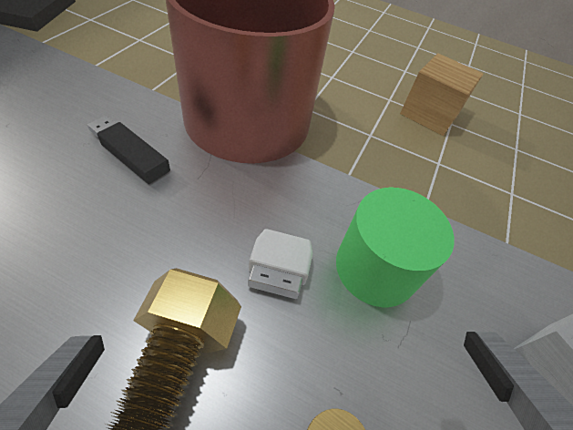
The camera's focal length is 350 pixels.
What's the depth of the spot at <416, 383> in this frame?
The depth is 14.4 cm.
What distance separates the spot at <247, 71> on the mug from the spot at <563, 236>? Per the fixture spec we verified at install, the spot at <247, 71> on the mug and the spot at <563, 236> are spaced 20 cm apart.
It comes to 20 cm.
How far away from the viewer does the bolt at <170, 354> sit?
The depth is 11.9 cm.
